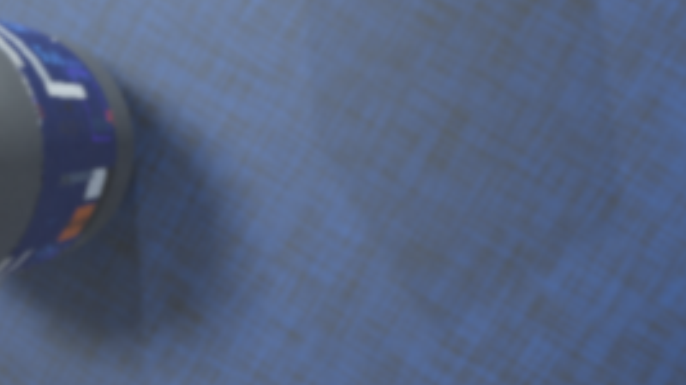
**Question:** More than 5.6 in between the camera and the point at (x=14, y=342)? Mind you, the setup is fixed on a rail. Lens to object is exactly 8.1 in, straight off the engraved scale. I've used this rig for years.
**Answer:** yes

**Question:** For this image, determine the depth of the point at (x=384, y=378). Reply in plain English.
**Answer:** That's 8 in.

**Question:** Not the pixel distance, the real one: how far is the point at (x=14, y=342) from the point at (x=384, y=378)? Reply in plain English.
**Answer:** I get 2.4 in.

